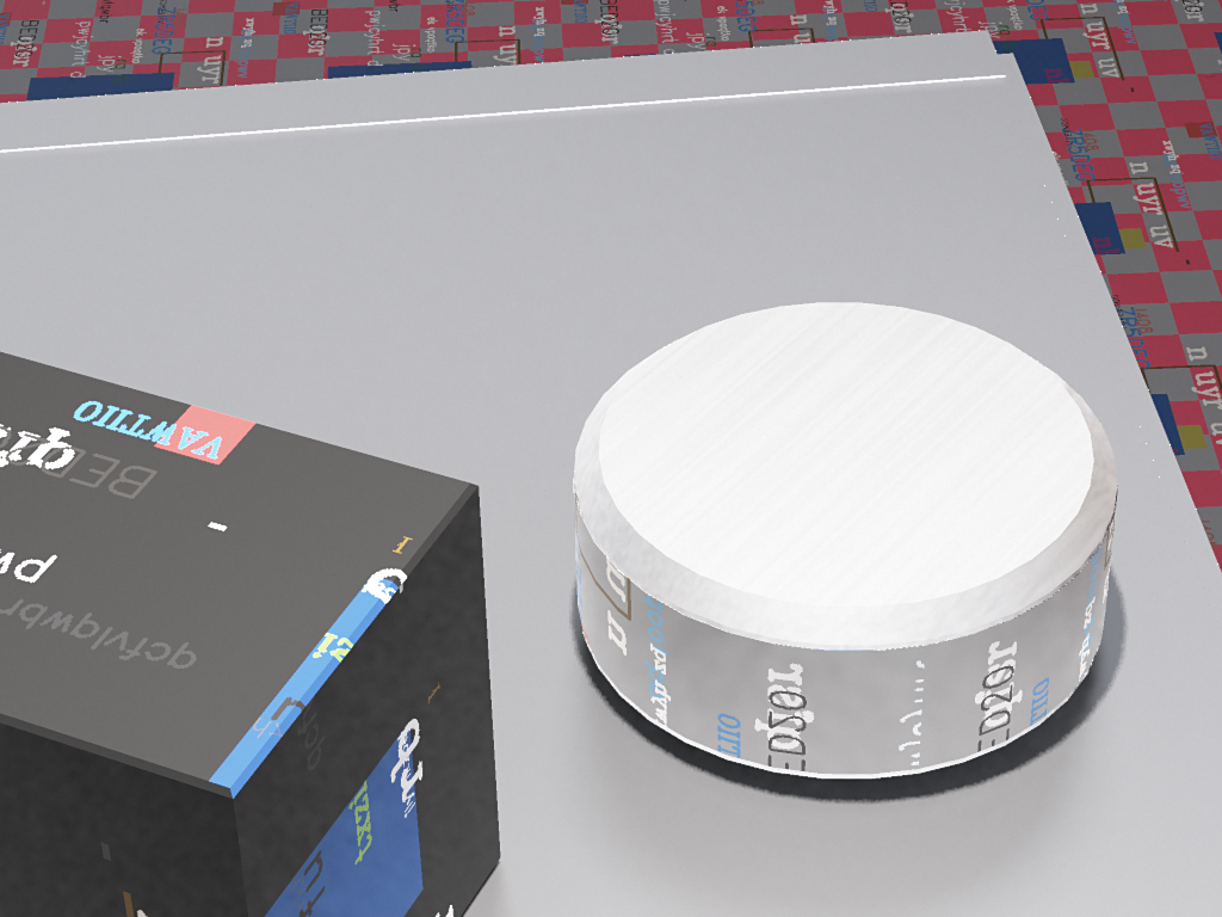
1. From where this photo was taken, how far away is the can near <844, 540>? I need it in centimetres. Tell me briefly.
47.8 cm or so.
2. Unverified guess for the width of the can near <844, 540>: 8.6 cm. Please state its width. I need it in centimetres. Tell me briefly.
Around 8.2 cm, I'd say.
